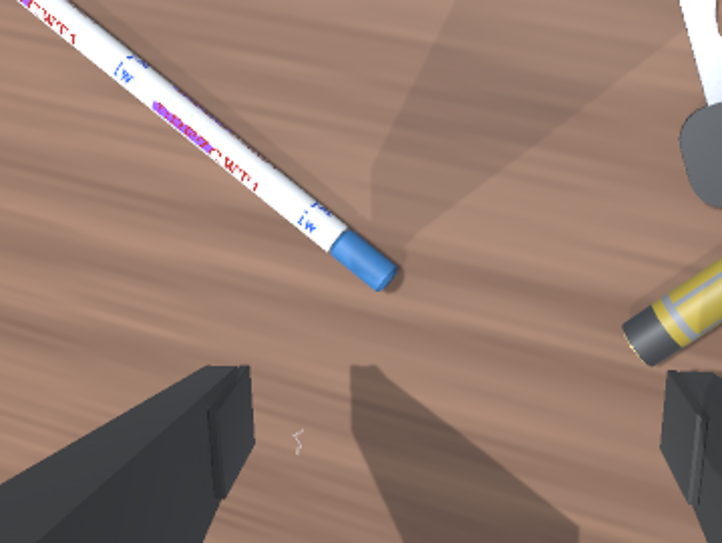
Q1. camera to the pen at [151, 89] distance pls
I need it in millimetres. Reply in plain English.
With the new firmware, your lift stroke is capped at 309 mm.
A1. The range from the camera to the pen at [151, 89] is 160 mm.

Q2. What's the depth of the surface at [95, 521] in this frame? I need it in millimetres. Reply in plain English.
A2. Seen from the camera, the surface at [95, 521] lies at a depth of 79 mm.

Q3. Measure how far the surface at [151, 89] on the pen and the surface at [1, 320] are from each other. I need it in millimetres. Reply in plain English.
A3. A string stretched from the surface at [151, 89] on the pen to the surface at [1, 320] would measure 84 mm.

